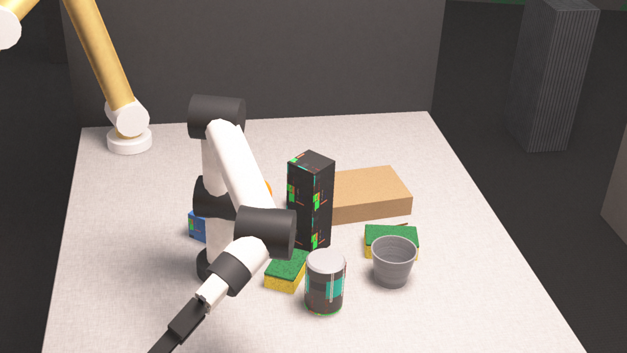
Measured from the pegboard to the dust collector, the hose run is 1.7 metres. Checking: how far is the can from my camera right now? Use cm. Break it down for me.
Physical size ≈ 12.7 cm
Opposite edges: (322, 316), (326, 248)
Size in the image = √((326 − 322)² + (316 − 248)²) = 68 px
Focal length ≈ 750 px
Depth = focal length × physical size ÷ size in the image = 750 × 12.7 ÷ 68 = 140.1 cm
